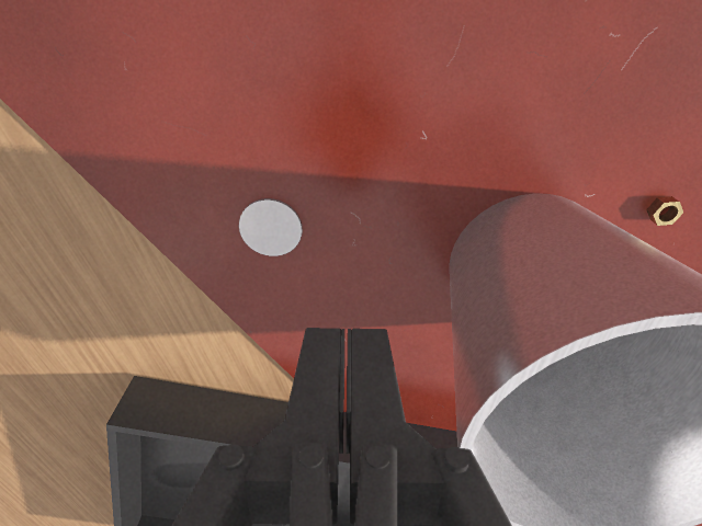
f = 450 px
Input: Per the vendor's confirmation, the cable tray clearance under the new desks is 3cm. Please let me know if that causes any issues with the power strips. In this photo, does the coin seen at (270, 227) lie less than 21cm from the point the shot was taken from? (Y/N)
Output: Y
